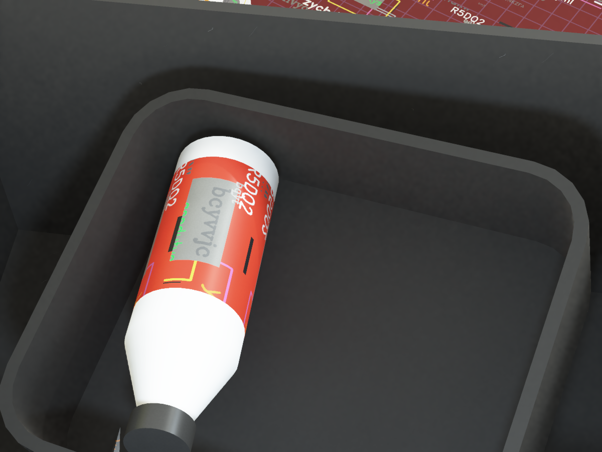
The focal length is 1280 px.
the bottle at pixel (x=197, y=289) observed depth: 23 inches
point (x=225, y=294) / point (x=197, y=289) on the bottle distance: 0.6 inches
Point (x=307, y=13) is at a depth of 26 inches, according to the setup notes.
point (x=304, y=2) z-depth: 90.7 inches
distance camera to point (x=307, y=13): 26 inches
